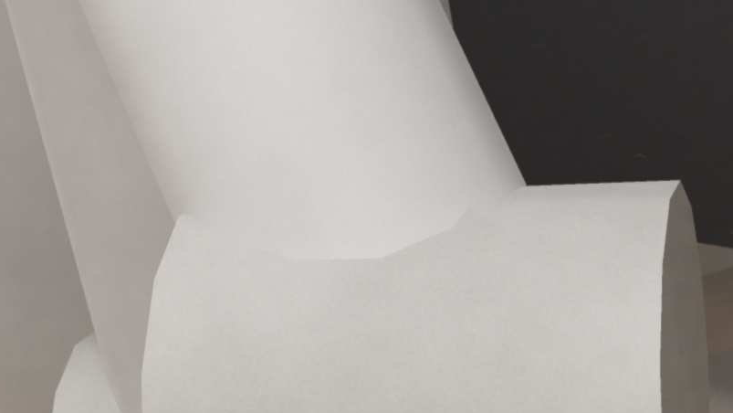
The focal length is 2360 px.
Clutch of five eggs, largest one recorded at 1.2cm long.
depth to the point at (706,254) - 93cm.
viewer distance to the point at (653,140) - 78.6cm.
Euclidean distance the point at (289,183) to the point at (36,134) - 33.8cm.
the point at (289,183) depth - 50.5cm.
